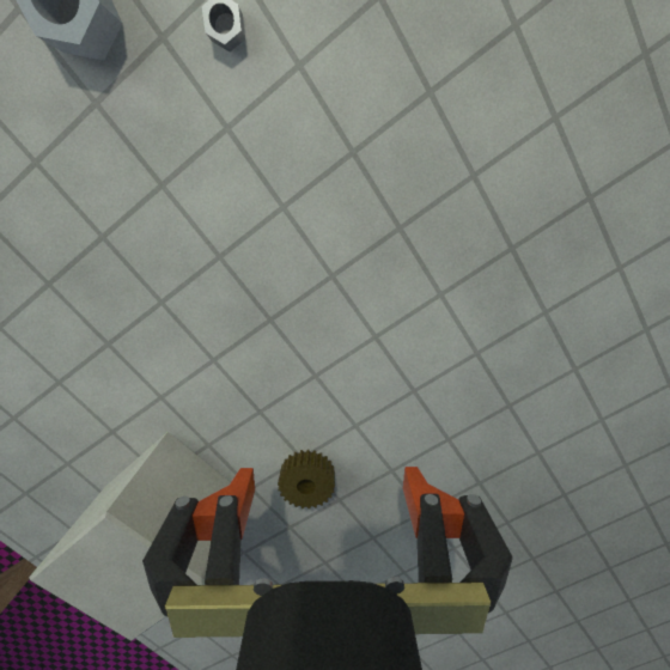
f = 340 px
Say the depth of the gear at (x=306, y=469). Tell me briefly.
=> Its depth is about 181 mm.
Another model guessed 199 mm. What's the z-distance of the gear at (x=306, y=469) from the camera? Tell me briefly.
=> About 181 mm.
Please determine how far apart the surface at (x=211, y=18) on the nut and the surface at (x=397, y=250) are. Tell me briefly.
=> About 109 mm apart.
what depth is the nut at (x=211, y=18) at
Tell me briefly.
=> I'd say 123 mm.
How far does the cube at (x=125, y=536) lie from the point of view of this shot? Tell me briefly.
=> It's about 138 mm away.
